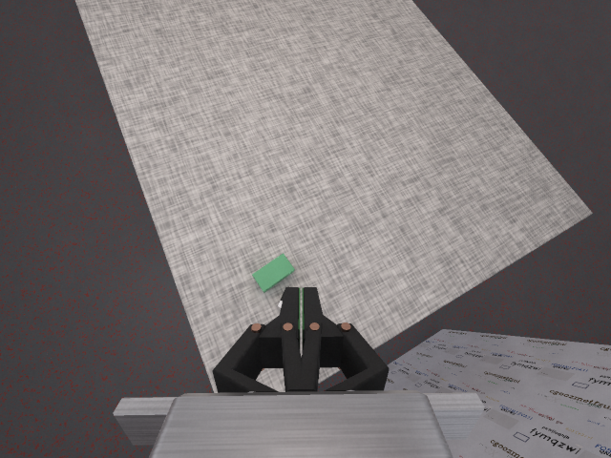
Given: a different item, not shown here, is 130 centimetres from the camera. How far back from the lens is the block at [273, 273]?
40.5 centimetres.

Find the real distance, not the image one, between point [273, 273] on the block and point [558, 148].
236.9 centimetres.

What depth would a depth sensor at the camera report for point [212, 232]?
44 centimetres.

